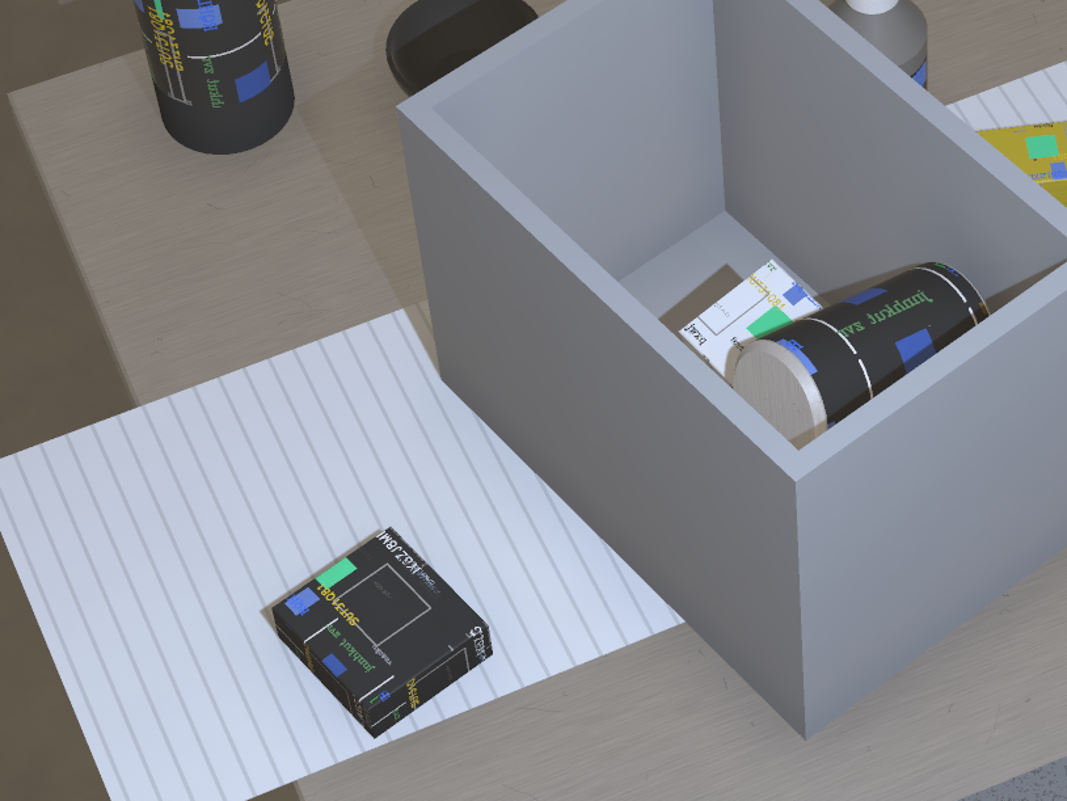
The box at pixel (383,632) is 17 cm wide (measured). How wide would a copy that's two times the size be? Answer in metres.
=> 0.34
